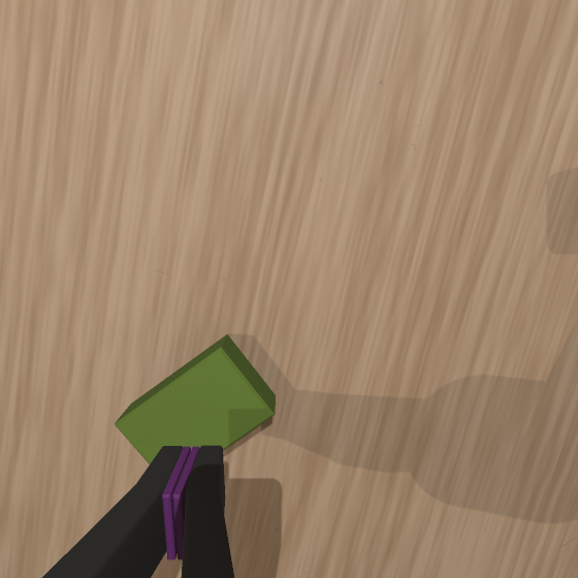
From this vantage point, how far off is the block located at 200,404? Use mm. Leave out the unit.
167

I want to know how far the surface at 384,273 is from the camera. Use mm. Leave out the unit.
180

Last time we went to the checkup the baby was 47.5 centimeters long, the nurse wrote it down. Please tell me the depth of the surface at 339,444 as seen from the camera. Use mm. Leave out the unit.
194

